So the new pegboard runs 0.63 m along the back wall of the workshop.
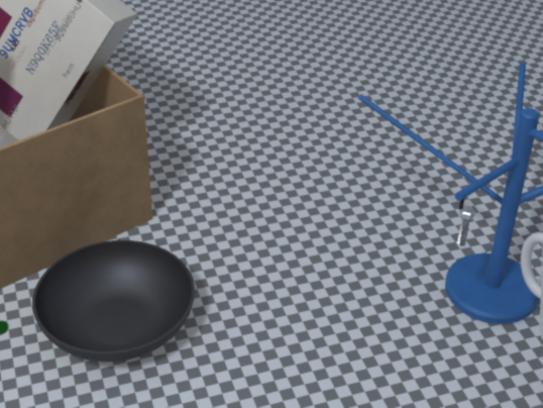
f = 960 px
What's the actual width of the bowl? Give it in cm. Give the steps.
Depth ≈ 95.9 cm
Edges: (32, 300), (193, 300)
Size in the image = 193 − 32 = 161 px
Real size = depth × size in the image ÷ focal length = 95.9 × 161 ÷ 960 = 16.1 cm
